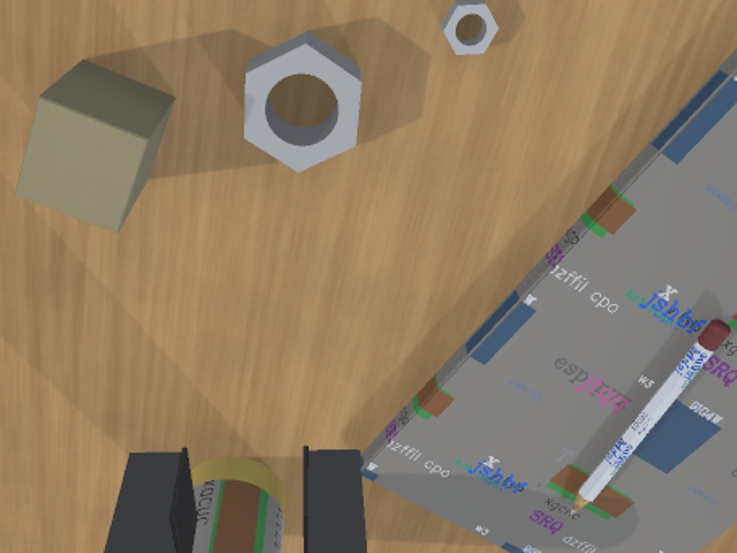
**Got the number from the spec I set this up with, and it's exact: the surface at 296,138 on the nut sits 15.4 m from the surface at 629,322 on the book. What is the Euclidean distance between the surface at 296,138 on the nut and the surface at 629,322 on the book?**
15.4 m can't be right. It looks like about 15.4 cm.

